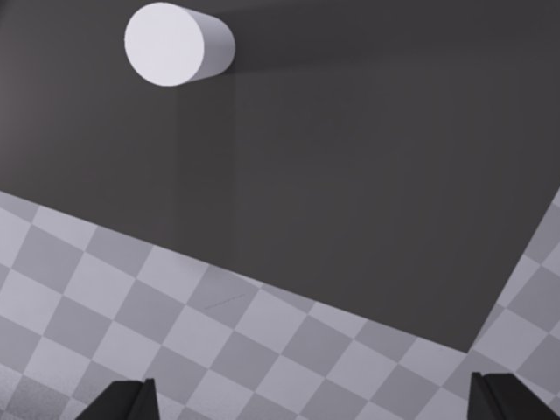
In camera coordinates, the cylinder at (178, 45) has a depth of 0.191 m.
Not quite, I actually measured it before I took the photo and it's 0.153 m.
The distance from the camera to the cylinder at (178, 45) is 0.153 m.
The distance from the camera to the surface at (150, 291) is 0.247 m.
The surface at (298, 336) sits 0.248 m from the camera.
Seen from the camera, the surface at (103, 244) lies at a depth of 0.241 m.
